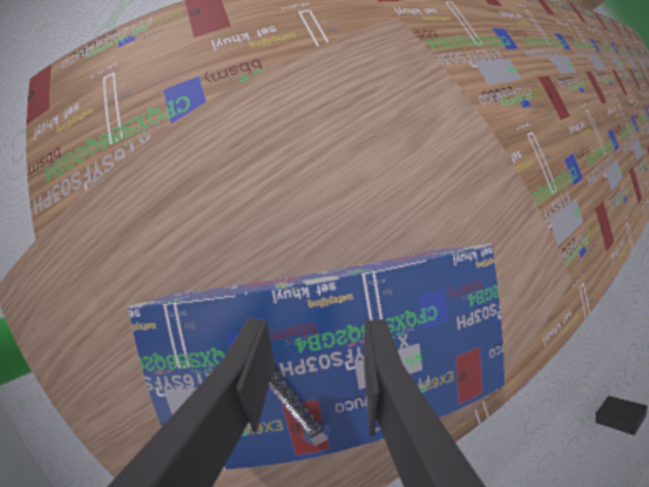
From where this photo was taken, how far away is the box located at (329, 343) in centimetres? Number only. 13.8
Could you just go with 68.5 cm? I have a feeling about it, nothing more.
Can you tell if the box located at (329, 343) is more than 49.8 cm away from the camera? No.
